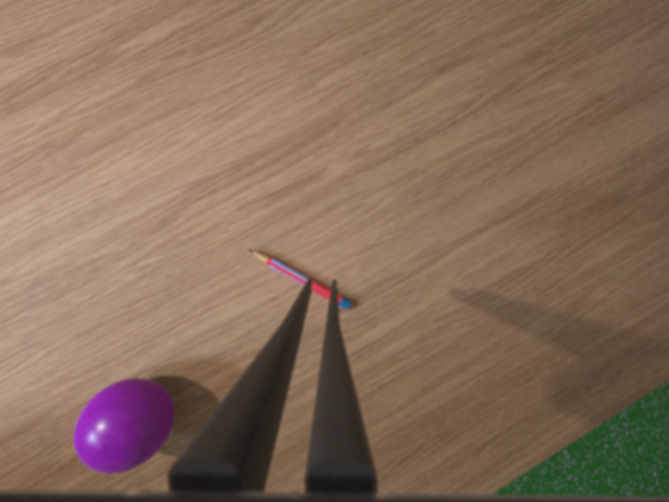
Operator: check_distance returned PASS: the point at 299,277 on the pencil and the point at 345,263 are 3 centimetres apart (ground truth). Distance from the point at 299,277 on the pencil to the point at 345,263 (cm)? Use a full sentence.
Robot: The distance from the point at 299,277 on the pencil to the point at 345,263 is 3 centimetres.
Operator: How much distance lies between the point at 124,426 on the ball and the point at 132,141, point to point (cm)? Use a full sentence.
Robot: Between the point at 124,426 on the ball and the point at 132,141, the distance is 15 centimetres.
